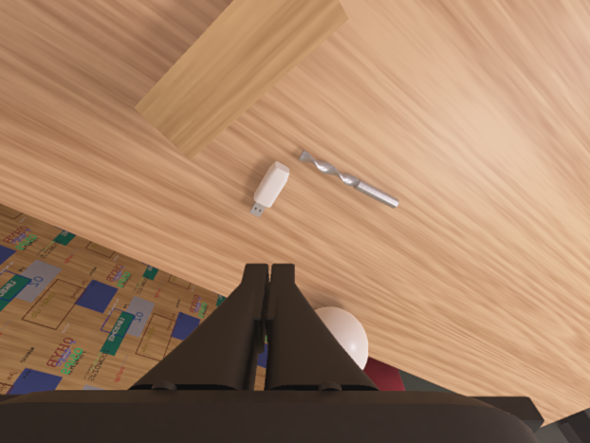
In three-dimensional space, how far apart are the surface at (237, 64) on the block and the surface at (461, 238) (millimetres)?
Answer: 217
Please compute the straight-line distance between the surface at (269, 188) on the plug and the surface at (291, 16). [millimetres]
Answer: 97
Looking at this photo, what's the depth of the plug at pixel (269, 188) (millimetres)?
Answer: 196
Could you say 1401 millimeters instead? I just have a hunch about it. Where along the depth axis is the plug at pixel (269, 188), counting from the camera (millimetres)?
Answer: 196
